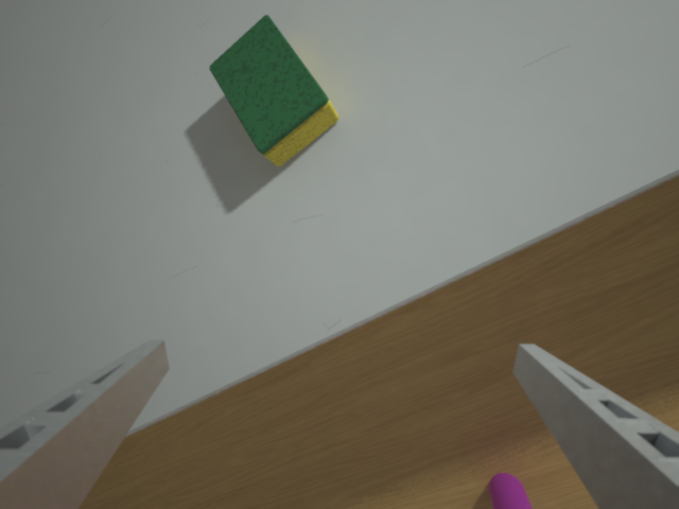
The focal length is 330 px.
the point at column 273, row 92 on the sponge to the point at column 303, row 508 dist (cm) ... 125
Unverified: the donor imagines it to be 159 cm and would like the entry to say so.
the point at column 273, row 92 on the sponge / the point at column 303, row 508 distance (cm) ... 125
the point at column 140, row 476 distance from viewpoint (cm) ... 127
